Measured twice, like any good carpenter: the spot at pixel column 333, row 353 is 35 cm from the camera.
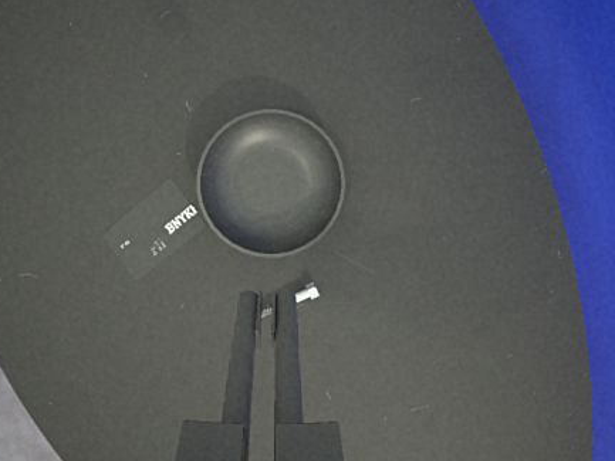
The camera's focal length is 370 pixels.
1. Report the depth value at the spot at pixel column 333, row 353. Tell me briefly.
The spot at pixel column 333, row 353 sits 35 cm from the camera.
